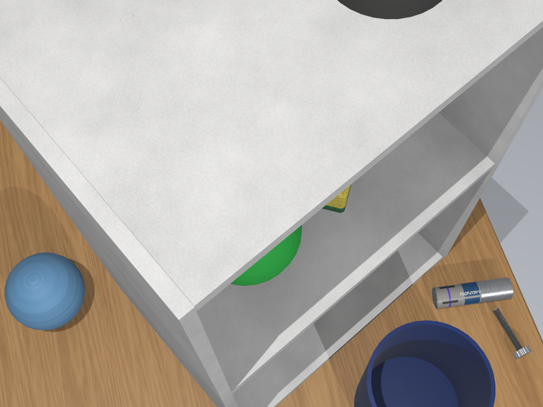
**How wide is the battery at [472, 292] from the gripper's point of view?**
0.017 meters

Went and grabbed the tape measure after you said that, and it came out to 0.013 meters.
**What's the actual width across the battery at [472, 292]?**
The stated value is 0.013 meters.

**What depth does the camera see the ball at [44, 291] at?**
0.454 meters.

